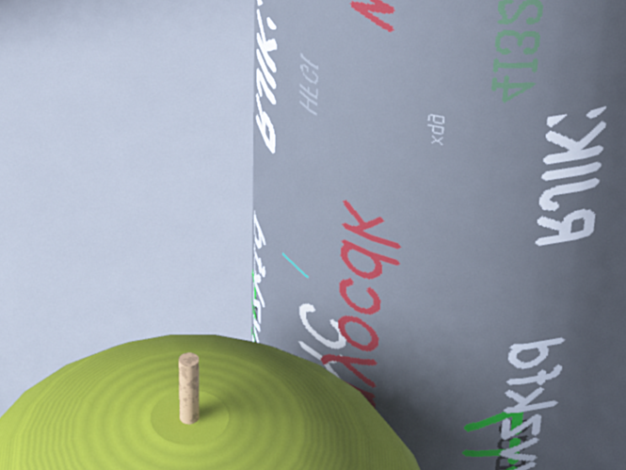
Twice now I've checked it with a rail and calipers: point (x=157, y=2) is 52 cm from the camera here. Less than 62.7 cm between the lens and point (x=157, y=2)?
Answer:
Yes.
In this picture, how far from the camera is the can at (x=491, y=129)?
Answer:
It's 34.4 cm away.
